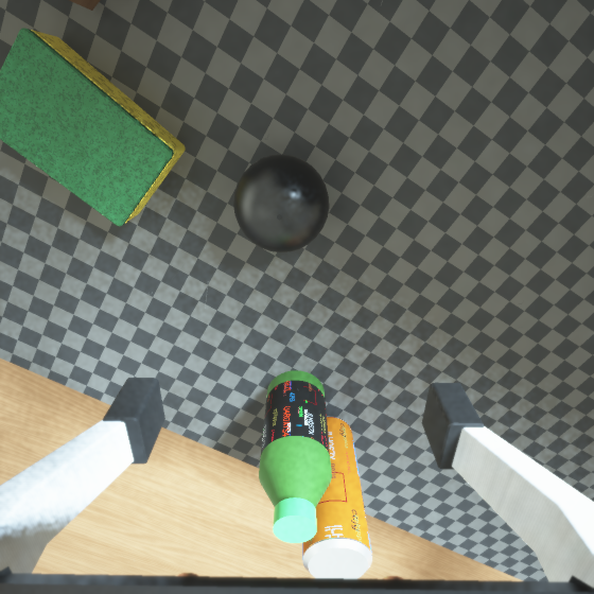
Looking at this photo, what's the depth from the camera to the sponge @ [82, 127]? Around 0.253 meters.
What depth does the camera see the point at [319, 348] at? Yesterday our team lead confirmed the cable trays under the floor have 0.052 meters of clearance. Around 0.371 meters.
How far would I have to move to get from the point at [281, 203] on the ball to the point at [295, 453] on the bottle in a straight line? Around 0.181 meters.
